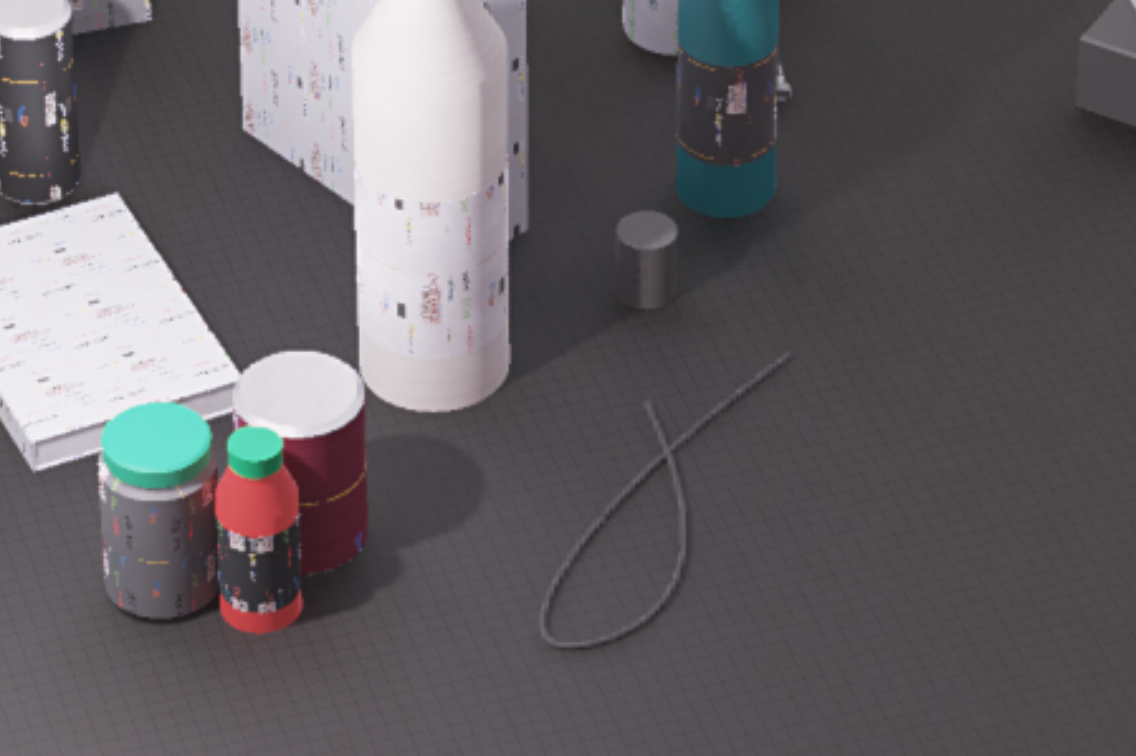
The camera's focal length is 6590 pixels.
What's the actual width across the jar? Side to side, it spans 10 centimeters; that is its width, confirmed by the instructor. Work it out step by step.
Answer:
Physical size ≈ 10.0 cm (as stated)
So the width is 10.0 cm.
